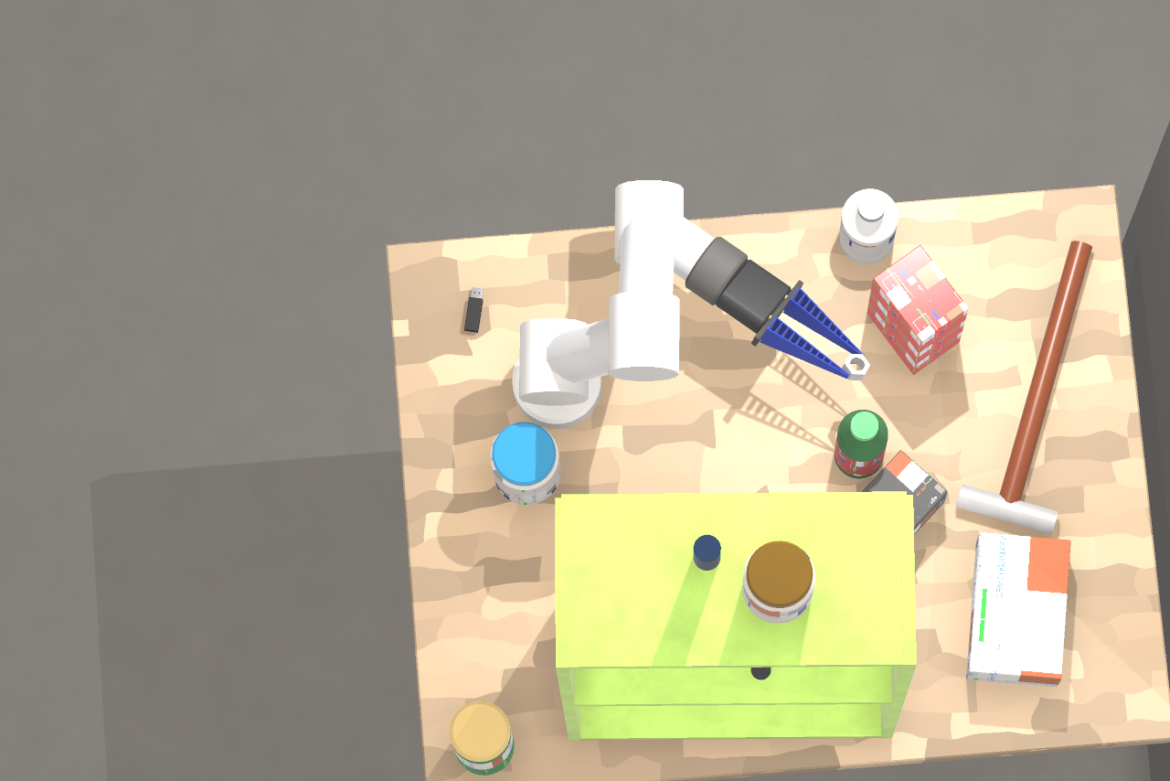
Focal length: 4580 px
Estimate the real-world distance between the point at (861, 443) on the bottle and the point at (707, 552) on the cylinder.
Around 0.52 m.
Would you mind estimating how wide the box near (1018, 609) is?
Around 0.1 m.
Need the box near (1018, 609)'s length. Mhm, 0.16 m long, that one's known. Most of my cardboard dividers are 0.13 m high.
0.16 m.
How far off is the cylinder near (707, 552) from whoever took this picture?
Around 4.42 m.
